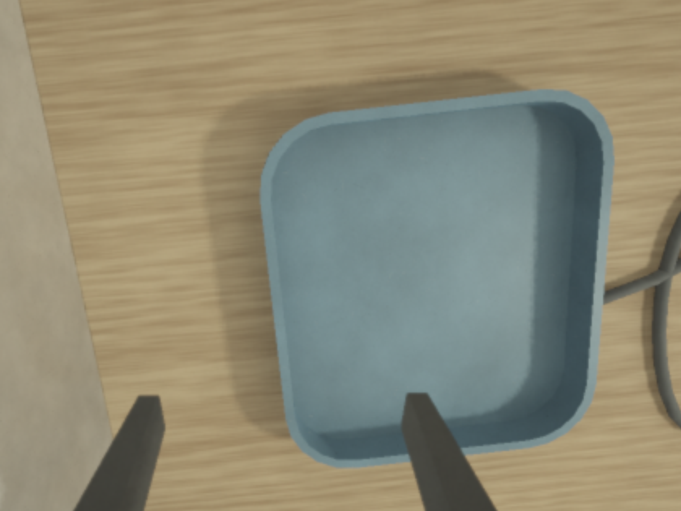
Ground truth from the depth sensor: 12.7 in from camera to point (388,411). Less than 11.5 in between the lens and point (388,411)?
No

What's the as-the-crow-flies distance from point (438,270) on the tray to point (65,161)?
About 9.7 in

